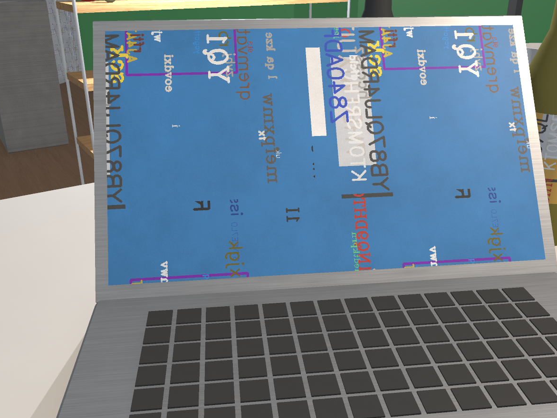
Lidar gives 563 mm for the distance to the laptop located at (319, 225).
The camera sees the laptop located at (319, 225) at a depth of 563 mm.
